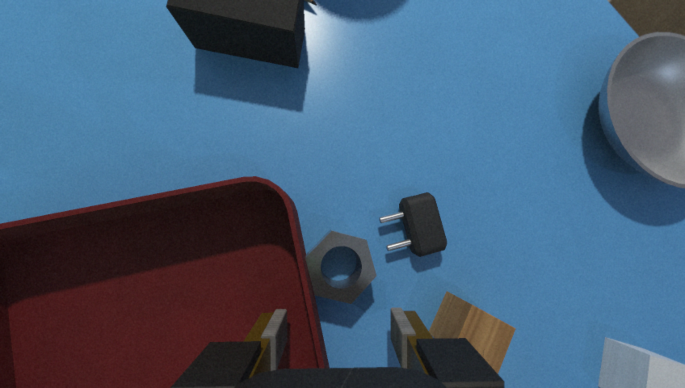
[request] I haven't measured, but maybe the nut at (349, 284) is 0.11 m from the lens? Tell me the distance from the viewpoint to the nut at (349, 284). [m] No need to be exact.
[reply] 0.15 m
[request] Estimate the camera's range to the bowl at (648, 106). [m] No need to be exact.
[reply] 0.2 m
